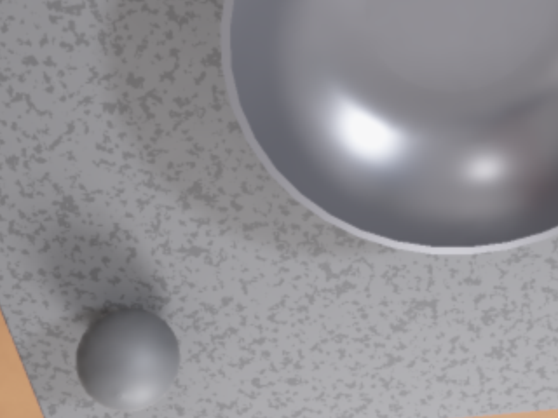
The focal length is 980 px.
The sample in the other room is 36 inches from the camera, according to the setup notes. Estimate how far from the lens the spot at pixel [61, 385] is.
~17.8 inches
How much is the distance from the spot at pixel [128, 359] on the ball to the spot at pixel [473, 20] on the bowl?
~7.4 inches
